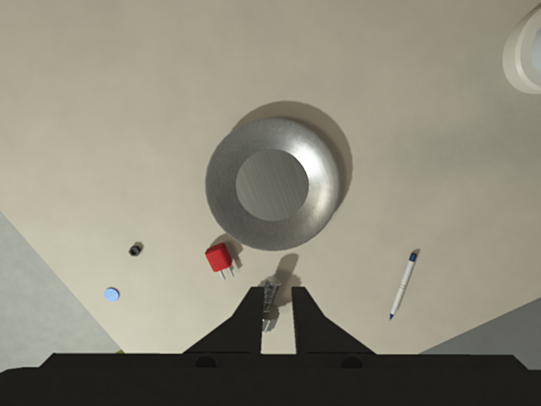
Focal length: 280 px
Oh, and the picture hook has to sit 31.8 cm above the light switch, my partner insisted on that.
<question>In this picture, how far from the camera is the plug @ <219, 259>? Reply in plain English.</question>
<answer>The camera is 36.1 cm from the plug @ <219, 259>.</answer>
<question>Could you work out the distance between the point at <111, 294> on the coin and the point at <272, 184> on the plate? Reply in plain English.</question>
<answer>It comes to 27.8 cm.</answer>
